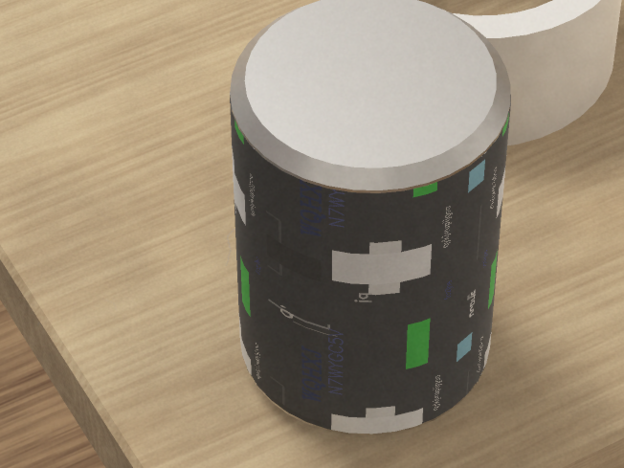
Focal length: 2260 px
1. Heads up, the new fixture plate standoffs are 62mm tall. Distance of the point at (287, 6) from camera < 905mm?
Yep
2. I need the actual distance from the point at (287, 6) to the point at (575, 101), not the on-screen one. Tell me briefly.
Somewhere around 109mm.
